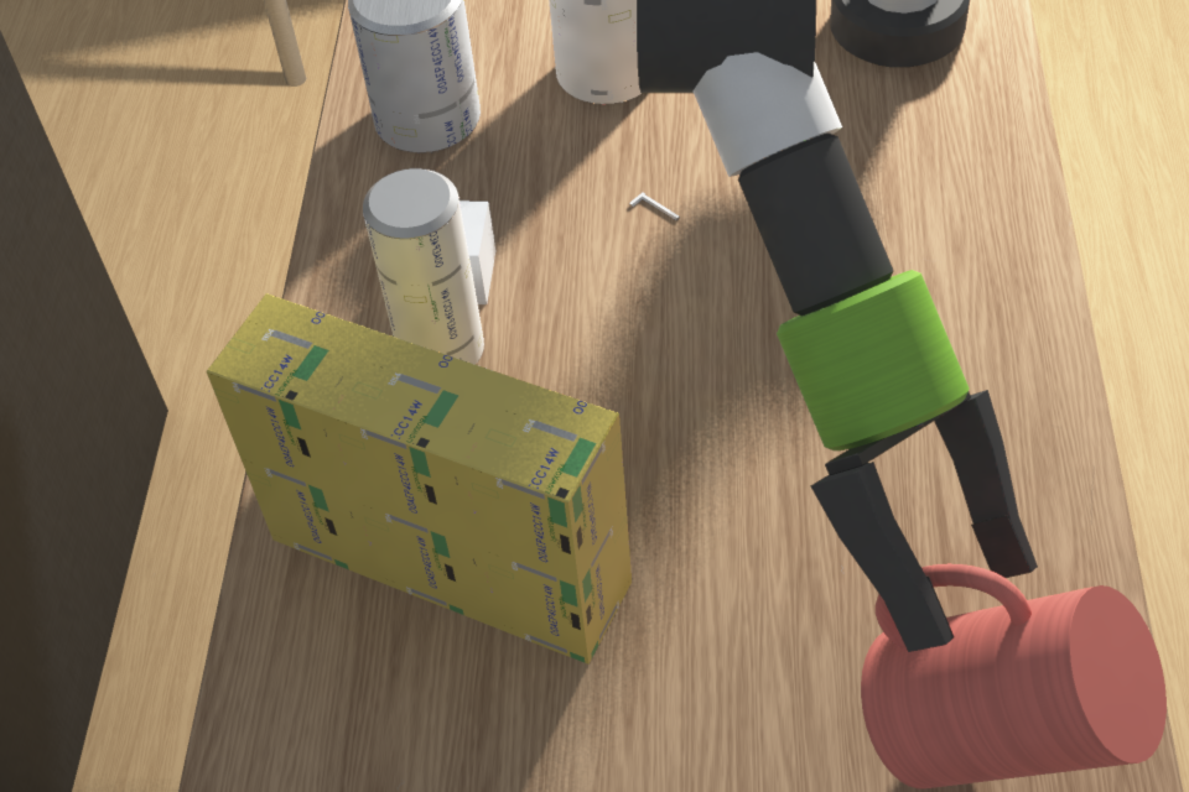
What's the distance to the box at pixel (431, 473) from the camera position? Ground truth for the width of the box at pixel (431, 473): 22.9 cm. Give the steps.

True span ≈ 22.9 cm (your figure)
Edges: (210, 384), (628, 549)
Span in the image = √((628 - 210)² + (549 - 384)²) = 449 px
Focal length ≈ 1610 px
Distance from the camera = focal length · true span / span in the image = 1610 · 22.9 / 449 = 82.1 cm
